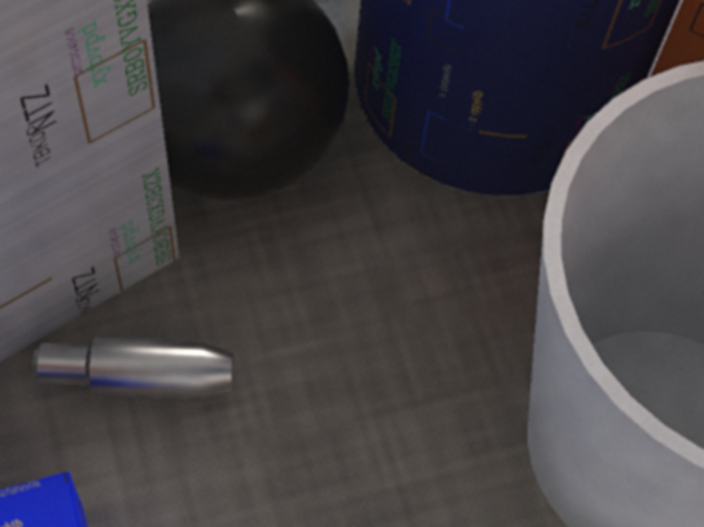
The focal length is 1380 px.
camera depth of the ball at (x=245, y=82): 31 cm
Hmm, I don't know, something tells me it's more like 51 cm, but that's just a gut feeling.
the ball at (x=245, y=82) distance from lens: 31 cm
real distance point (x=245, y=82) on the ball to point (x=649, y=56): 9 cm
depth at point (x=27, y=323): 32 cm
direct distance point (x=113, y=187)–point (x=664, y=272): 13 cm
